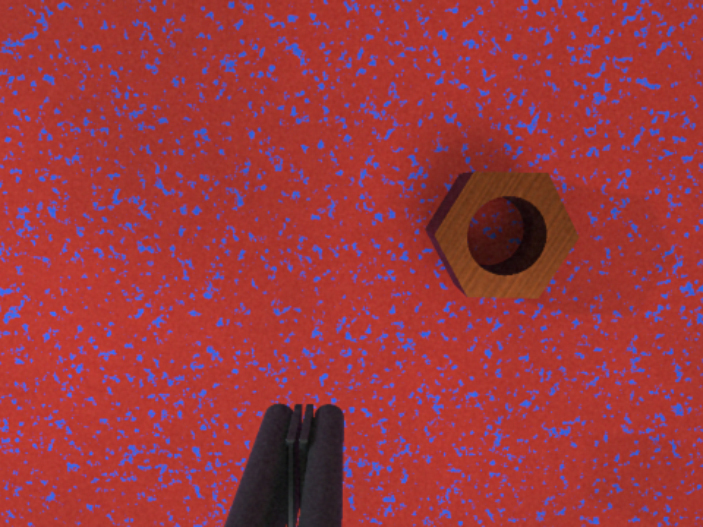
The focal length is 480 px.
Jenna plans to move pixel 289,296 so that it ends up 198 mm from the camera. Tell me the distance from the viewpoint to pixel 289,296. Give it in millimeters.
approximately 170 mm
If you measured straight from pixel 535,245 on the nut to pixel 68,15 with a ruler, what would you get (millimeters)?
approximately 168 mm
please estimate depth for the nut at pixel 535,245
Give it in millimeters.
approximately 153 mm
